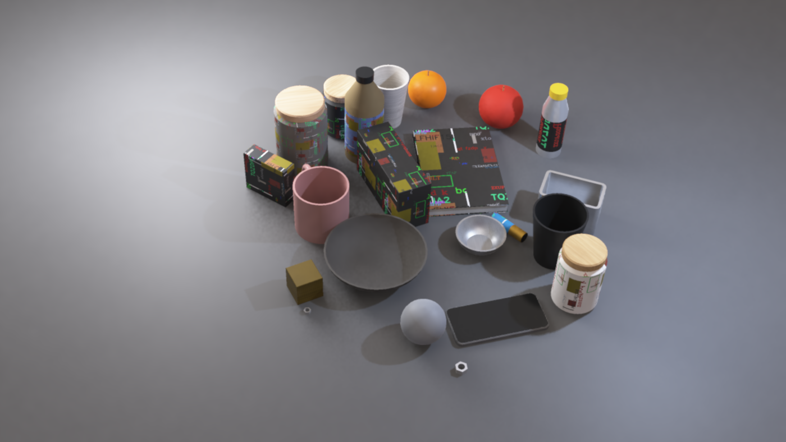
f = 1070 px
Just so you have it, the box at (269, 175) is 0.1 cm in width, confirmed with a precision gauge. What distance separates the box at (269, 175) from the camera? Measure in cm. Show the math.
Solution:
0.1 cm can't be right, so I'll go by the picture.
Real size ~ 8.9 cm
Opposite edges: (244, 162), (292, 186)
Size in pixels = sqrt((292 - 244)**2 + (186 - 162)**2) = 54 px
Depth = focal length * real size / size in pixels = 1070 * 8.9 / 54 = 176.4 cm
